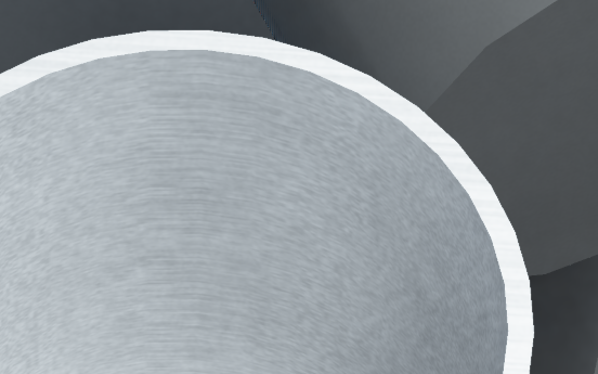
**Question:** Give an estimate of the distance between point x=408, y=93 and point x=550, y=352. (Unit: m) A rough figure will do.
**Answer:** 0.13 m

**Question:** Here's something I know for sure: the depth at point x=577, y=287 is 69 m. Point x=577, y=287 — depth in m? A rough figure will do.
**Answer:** 69 m can't be right. It looks like about 0.71 m.

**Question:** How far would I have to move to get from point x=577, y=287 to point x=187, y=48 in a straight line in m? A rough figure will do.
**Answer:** 0.26 m

